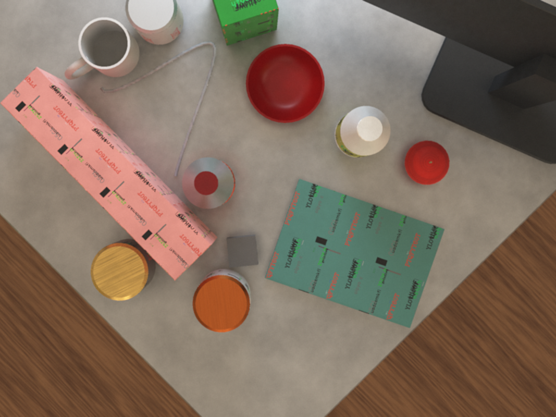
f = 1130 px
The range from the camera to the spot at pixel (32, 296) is 7.7 feet.
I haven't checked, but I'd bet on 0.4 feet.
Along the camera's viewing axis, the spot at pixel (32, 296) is 7.7 feet out.
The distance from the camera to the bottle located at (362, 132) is 4.5 feet.
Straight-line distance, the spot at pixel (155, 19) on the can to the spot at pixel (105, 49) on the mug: 0.5 feet.
